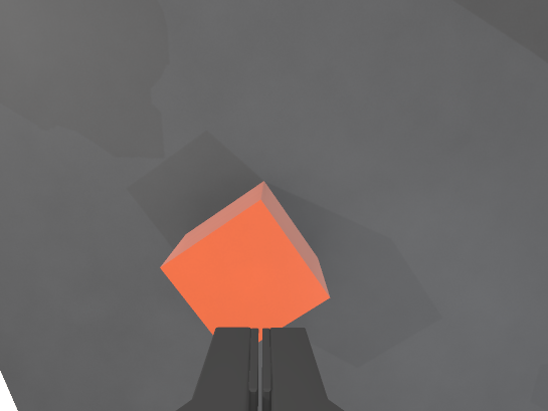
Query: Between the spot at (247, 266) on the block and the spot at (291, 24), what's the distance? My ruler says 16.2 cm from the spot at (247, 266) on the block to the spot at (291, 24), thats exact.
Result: 16.2 cm
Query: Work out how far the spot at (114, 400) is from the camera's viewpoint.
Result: ~33.4 cm
